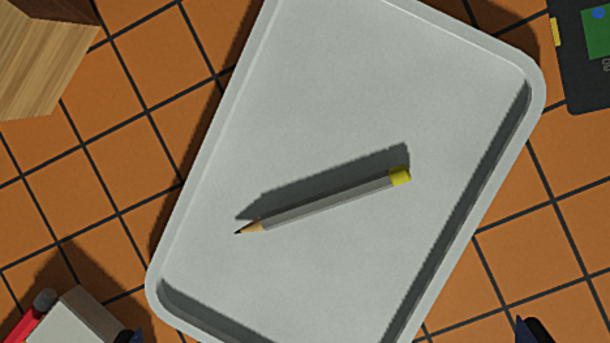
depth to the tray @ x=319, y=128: 0.262 metres
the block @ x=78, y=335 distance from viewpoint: 0.286 metres
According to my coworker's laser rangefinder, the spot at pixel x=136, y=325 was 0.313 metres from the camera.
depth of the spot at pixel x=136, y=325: 0.313 metres
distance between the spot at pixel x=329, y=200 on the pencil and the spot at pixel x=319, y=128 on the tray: 0.034 metres
